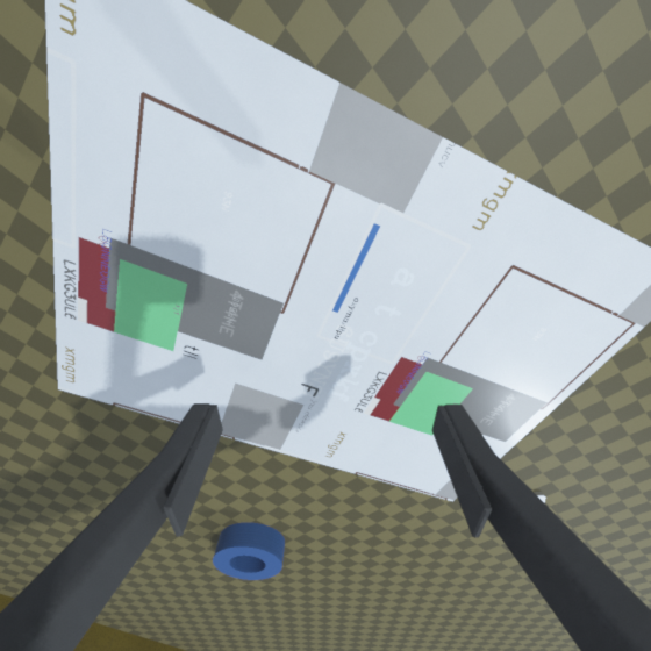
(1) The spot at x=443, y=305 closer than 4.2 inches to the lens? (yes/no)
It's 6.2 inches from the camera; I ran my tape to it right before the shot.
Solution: no
